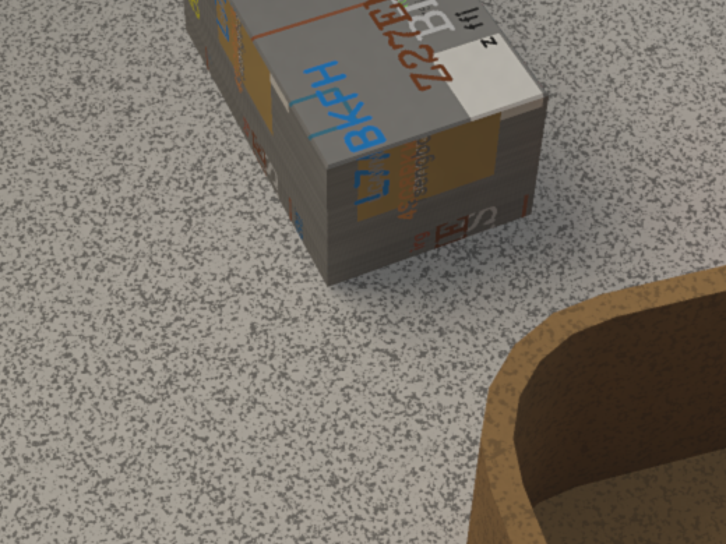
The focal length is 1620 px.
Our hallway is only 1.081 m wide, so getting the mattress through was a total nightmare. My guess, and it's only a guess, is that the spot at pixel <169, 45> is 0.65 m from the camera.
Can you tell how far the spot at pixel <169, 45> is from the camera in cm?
The camera is separated from the spot at pixel <169, 45> by 53.5 centimeters.

